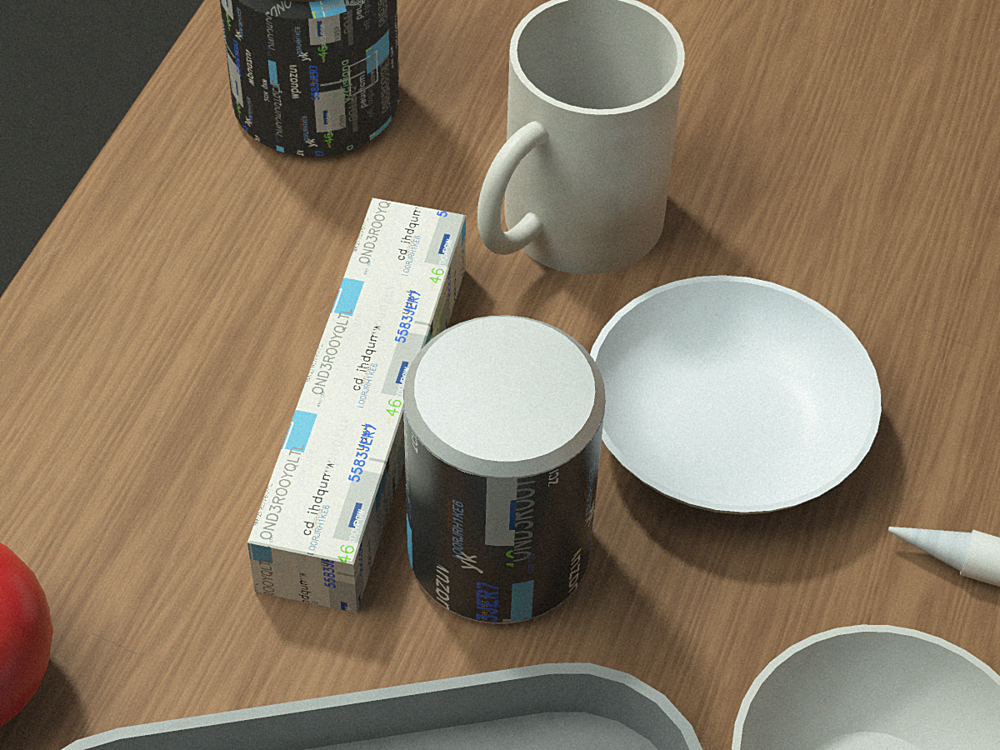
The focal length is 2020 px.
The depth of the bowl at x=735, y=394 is 867 mm.
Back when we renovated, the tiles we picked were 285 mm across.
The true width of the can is 72 mm.
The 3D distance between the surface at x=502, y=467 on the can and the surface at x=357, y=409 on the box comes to 119 mm.
